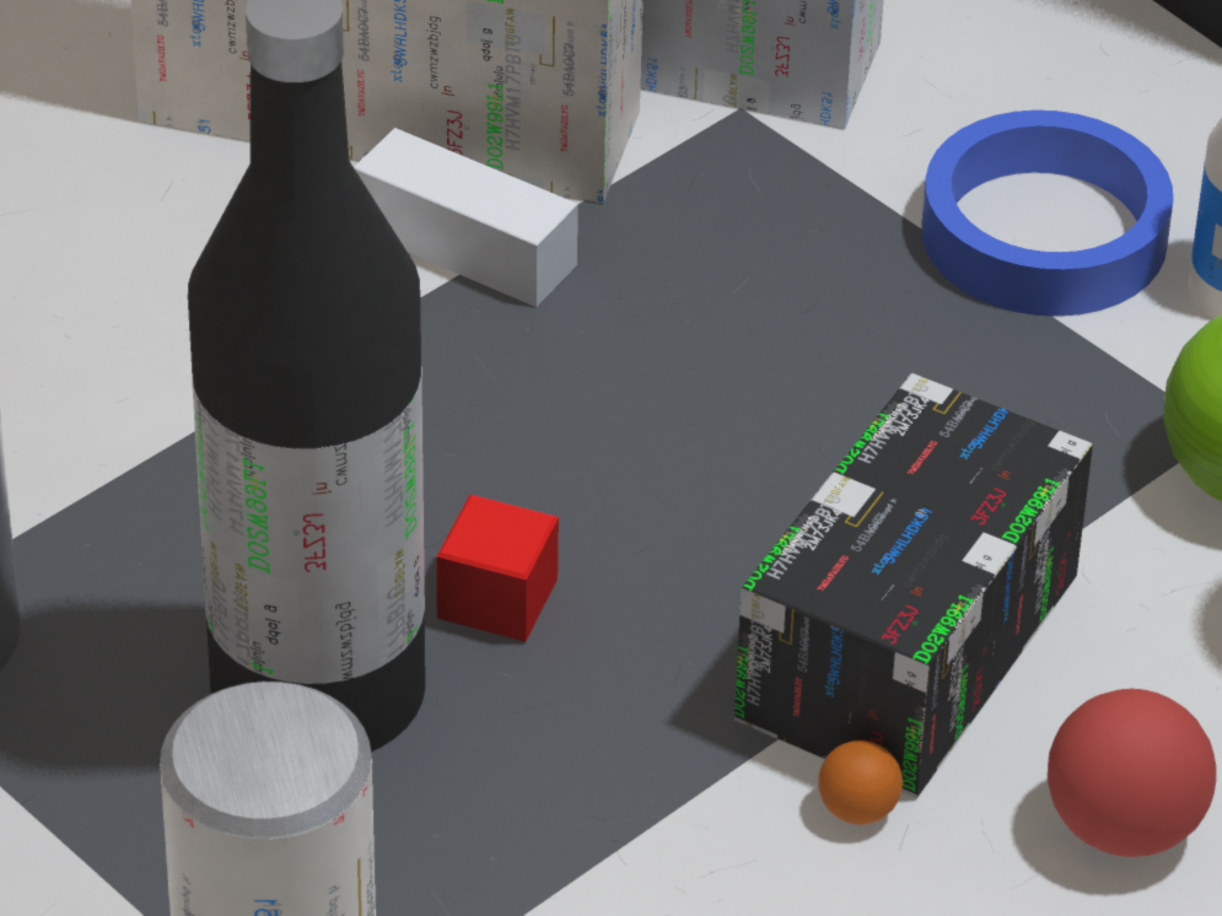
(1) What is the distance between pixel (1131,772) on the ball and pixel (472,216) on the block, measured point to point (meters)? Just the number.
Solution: 0.4
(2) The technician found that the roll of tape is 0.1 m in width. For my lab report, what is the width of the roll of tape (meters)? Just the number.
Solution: 0.1
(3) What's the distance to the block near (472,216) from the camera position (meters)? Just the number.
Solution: 1.9
